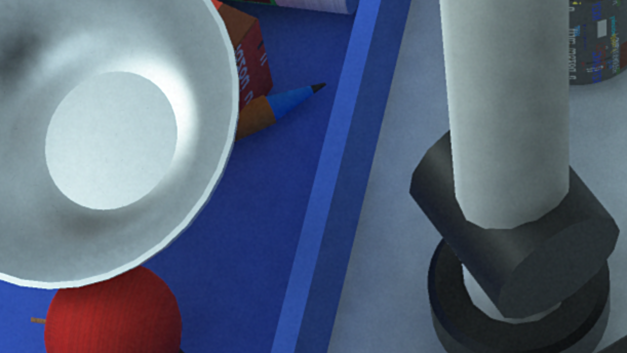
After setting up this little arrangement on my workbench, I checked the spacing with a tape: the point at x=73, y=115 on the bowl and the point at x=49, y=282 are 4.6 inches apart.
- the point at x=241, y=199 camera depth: 49.6 inches
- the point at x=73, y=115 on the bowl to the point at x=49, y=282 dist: 4.6 inches
